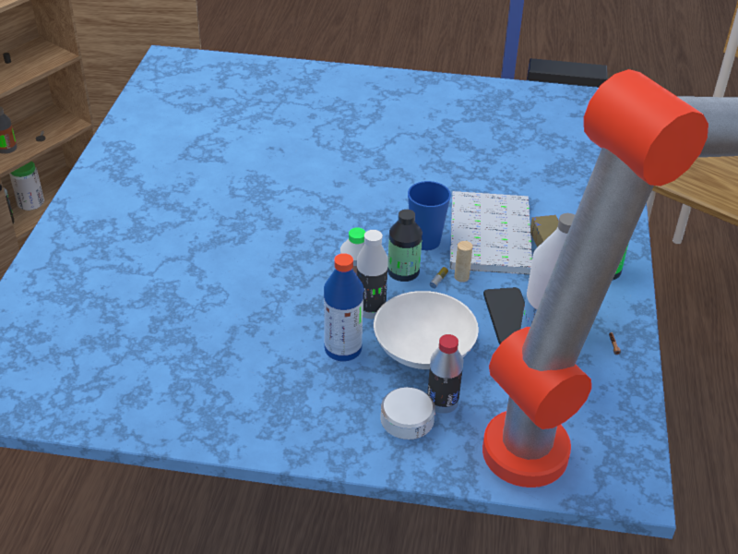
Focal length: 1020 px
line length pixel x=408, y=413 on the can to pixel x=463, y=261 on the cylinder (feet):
1.2
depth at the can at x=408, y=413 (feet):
5.2
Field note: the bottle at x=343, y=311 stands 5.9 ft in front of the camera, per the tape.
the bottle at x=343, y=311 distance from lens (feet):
5.9
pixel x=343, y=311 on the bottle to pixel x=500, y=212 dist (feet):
1.8
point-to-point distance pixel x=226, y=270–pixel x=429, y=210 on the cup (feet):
1.4
